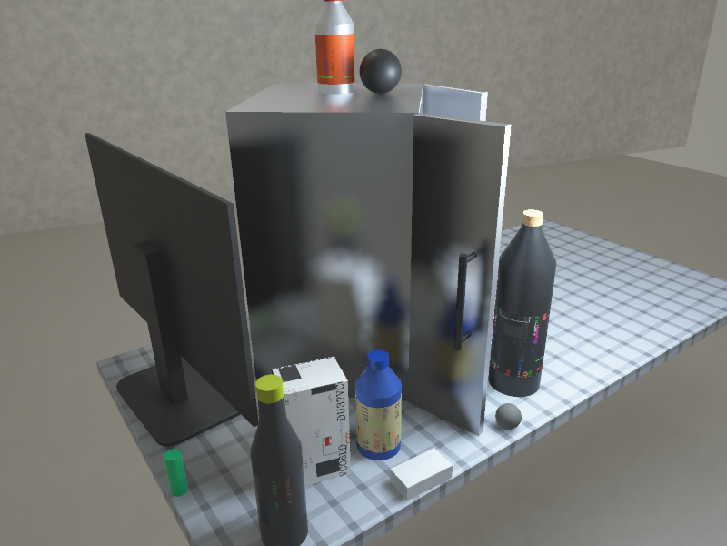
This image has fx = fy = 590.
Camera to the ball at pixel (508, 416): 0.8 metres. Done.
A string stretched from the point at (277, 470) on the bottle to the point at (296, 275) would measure 0.29 metres.
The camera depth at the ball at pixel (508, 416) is 0.8 metres.
